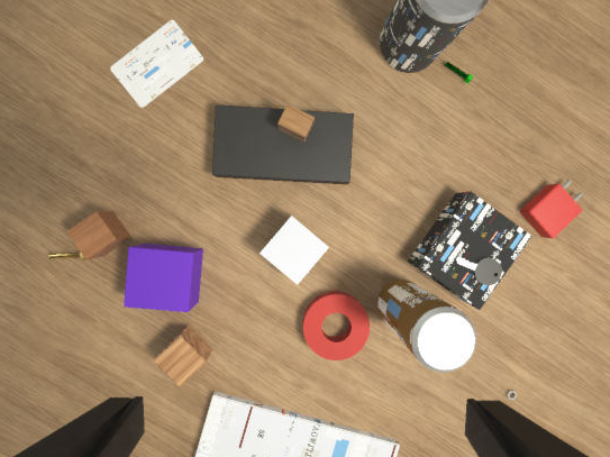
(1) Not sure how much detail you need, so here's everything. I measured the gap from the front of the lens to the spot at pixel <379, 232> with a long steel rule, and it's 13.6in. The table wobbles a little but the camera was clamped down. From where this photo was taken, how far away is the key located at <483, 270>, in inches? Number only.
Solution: 12.4
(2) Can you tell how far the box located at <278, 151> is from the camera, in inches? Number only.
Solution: 12.5
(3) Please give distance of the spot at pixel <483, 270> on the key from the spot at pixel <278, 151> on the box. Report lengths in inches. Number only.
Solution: 7.5
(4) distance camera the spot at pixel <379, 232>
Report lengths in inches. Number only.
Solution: 13.6
